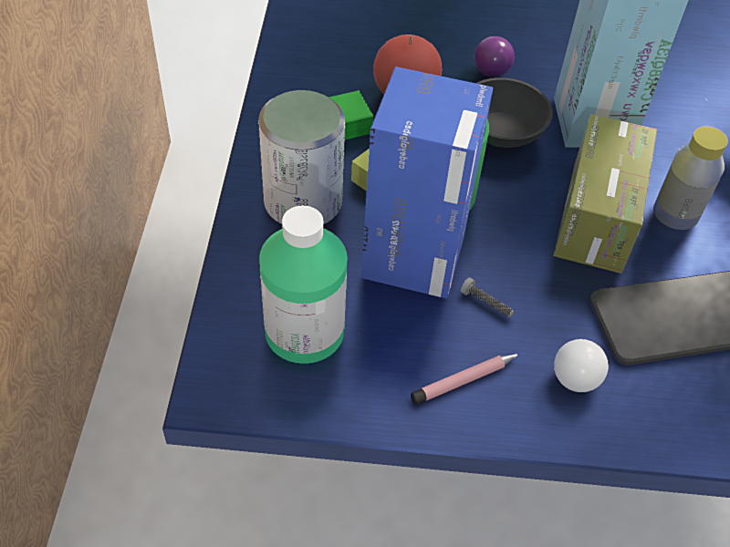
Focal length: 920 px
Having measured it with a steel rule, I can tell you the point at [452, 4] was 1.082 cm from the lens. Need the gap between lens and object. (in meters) About 1.082 meters, going by the photo. Is 1.082 cm a typo?
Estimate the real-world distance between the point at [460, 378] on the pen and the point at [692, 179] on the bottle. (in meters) 0.285 meters
